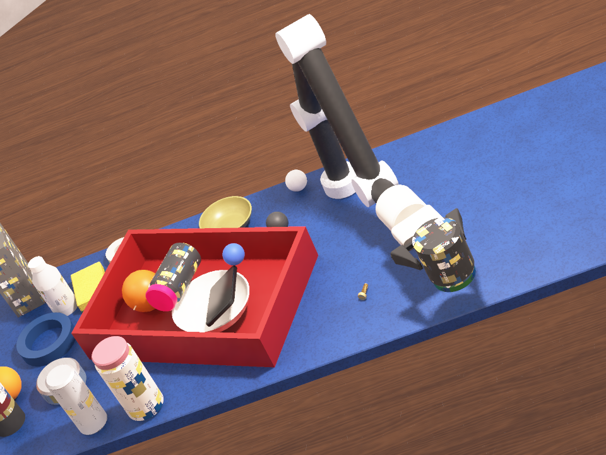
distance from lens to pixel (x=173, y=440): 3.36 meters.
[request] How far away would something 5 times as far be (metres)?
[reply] 16.8 meters
